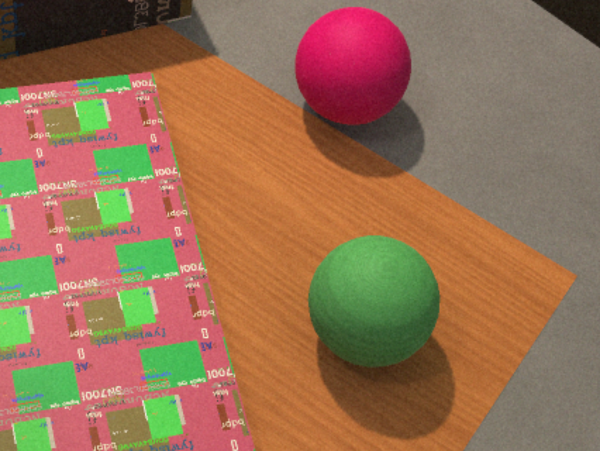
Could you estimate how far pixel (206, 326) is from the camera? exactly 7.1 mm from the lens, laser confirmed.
I think there's been a mix-up: it looks like 554 mm, not 7.1 mm.
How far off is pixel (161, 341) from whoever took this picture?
547 mm
